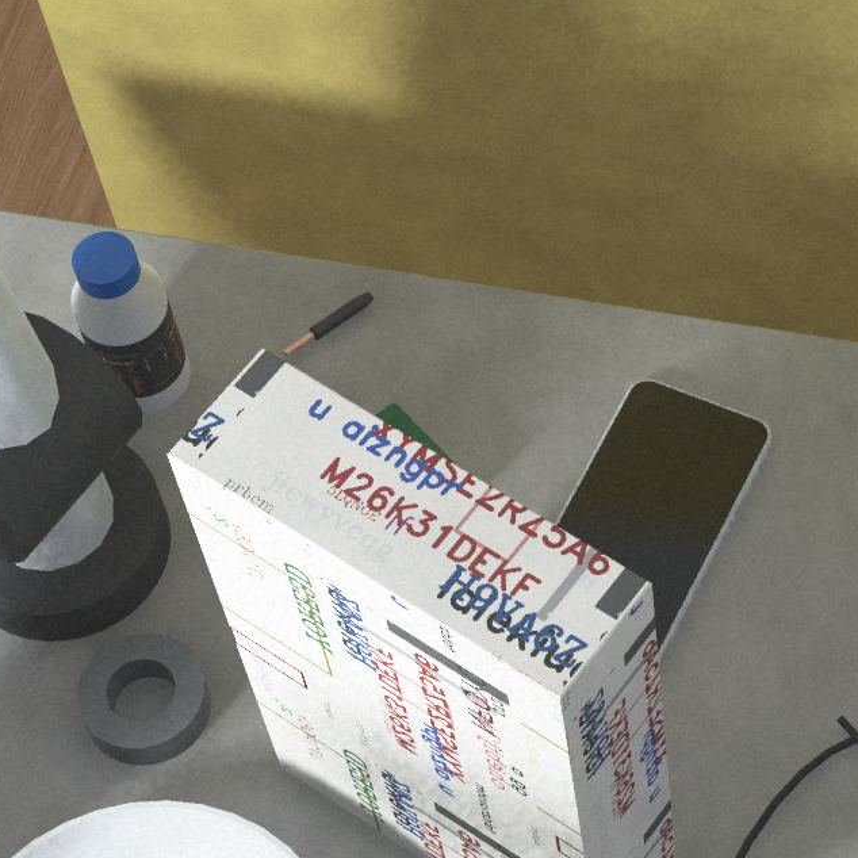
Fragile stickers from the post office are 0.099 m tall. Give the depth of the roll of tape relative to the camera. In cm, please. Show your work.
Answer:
True size: about 5.8 cm
Edges: (84, 723), (204, 675)
Size in the image = sqrt((204 - 84)^2 + (723 - 675)^2) = 129 px
Focal length: about 2910 px
Depth = focal length * true size / size in the image = 2910 * 5.8 / 129 = 130.8 cm
